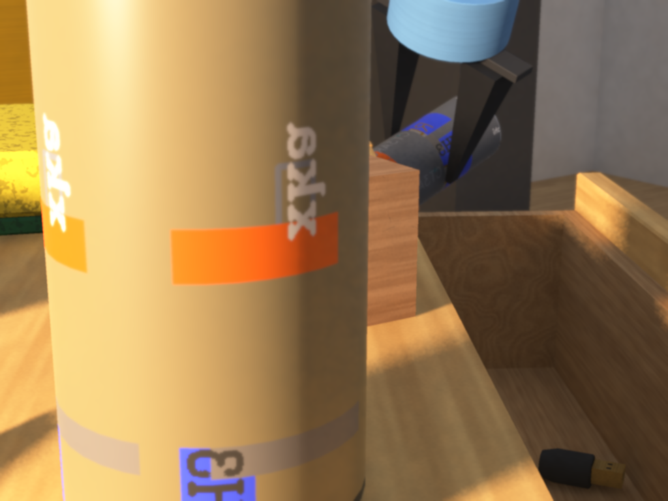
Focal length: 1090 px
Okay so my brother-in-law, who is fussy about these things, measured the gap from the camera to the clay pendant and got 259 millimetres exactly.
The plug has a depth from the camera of 422 millimetres.
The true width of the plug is 13 millimetres.
